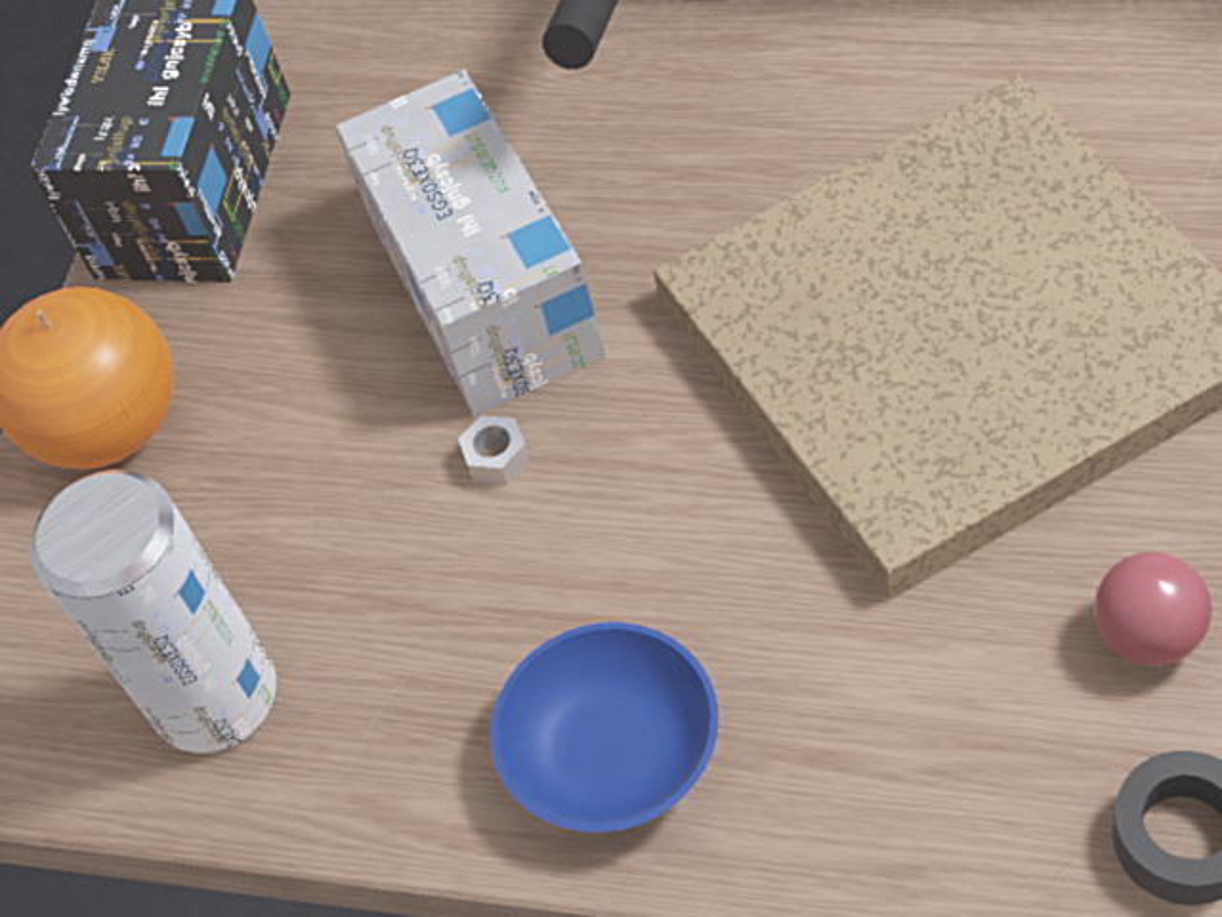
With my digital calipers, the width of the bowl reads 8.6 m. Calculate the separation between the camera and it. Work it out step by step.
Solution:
8.6 m can't be right, so I'll go by the picture.
Real size ≈ 8.6 cm
Opposite edges: (491, 726), (716, 726)
Size in pixels = 716 − 491 = 225 px
Focal length ≈ 1980 px
Depth = focal length × real size ÷ size in pixels = 1980 × 8.6 ÷ 225 = 75.7 cm
